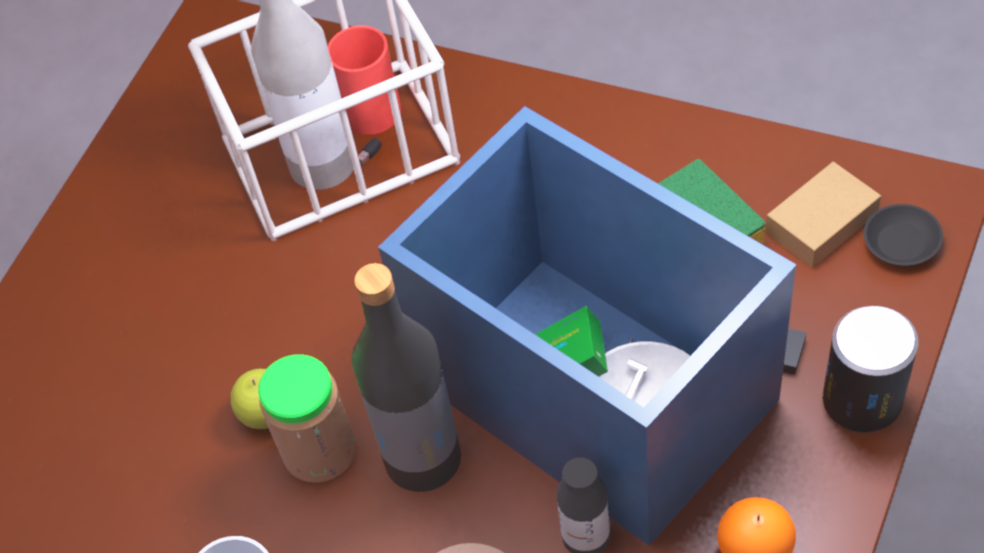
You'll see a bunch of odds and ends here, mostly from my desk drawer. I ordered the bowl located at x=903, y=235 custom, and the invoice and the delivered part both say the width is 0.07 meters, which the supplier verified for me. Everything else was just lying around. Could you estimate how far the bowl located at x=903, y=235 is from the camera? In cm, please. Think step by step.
Actual span: about 7.0 cm (your figure)
Opposite edges: (864, 234), (942, 234)
Span in pixels = 942 - 864 = 78 px
Focal length: about 1550 px
Depth = focal length * actual span / span in pixels = 1550 * 7.0 / 78 = 139.1 cm
